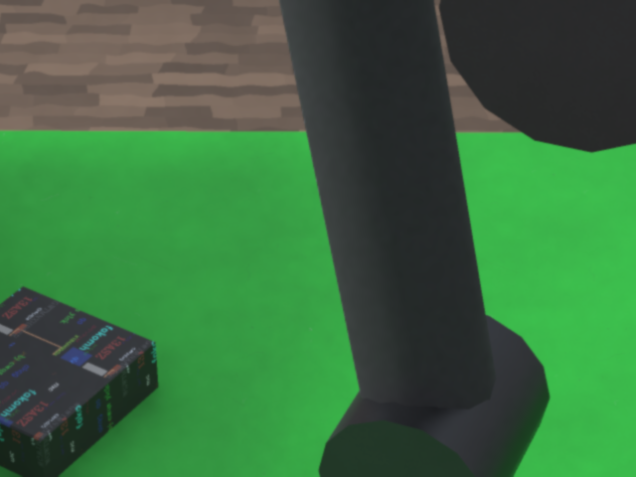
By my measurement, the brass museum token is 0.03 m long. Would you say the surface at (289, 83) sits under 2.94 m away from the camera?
yes
